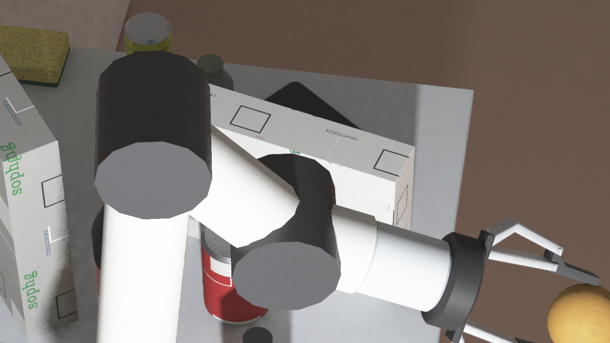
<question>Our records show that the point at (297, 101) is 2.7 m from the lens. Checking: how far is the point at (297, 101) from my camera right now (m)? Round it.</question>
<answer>2.7 m</answer>
